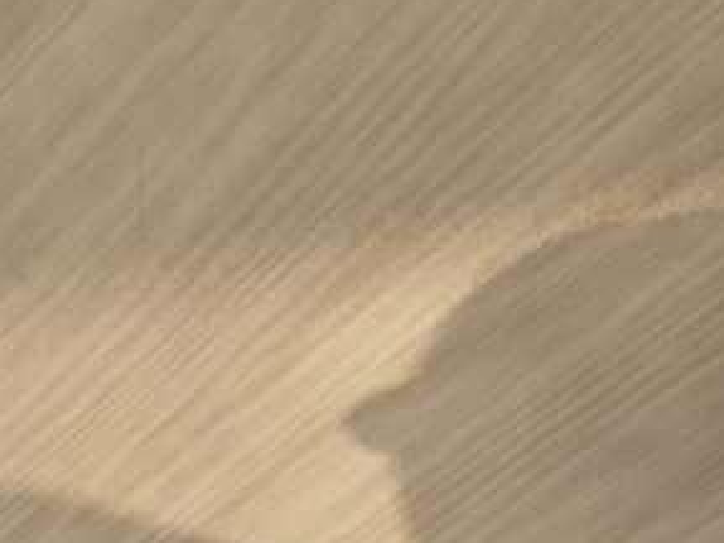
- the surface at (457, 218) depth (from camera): 17.2cm
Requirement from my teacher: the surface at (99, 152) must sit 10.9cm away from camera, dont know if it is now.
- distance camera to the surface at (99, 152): 19.4cm
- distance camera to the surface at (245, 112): 18.2cm
